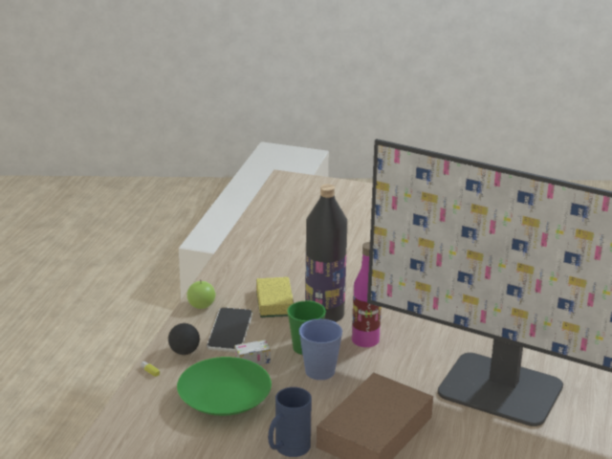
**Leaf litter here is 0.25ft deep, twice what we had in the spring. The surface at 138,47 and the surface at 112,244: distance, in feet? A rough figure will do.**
3ft

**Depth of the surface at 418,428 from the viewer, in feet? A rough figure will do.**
7ft

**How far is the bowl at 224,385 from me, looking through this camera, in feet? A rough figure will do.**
8ft

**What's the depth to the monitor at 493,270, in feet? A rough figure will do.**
7ft

